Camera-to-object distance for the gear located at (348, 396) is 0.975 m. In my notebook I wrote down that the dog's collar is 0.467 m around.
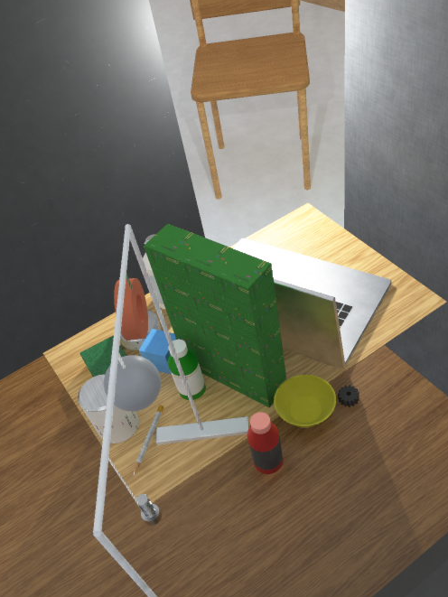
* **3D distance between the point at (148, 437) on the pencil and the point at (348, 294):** 0.473 m
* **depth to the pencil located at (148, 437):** 0.988 m
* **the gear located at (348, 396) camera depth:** 0.975 m
